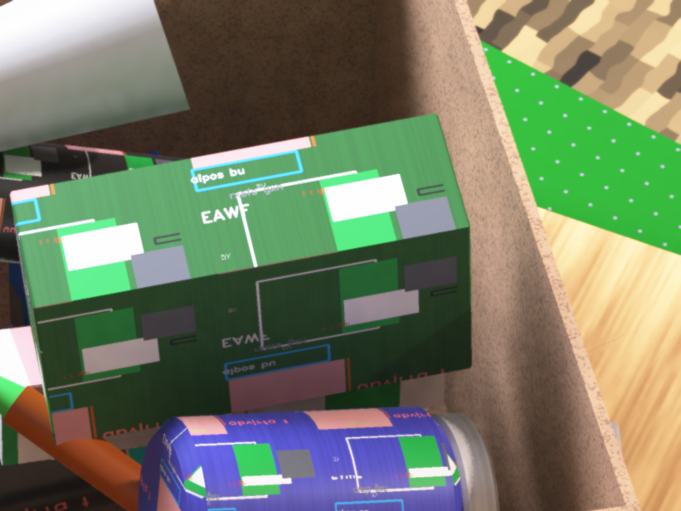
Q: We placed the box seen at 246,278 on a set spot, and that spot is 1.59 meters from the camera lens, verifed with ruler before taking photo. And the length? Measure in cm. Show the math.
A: Depth ≈ 159.0 cm (from the question)
Edges: (30, 319), (469, 238)
Apparent size = √((469 − 30)² + (319 − 238)²) = 446 px
Focal length ≈ 4100 px
Physical size = depth × apparent size ÷ focal length = 159.0 × 446 ÷ 4100 = 17.3 cm
